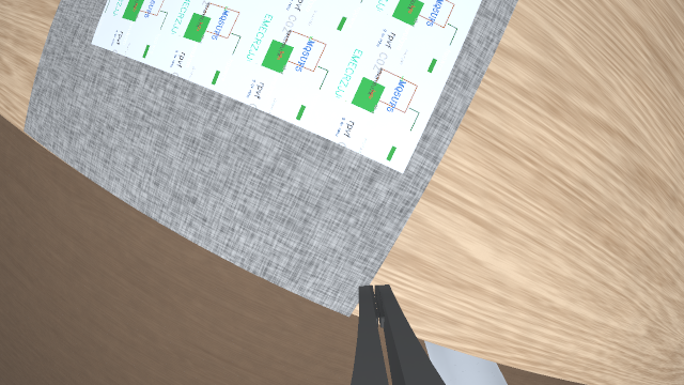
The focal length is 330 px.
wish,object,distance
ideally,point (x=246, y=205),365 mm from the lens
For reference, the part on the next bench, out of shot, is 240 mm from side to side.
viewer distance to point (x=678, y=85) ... 208 mm
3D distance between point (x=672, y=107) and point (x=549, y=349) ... 293 mm
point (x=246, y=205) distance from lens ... 248 mm
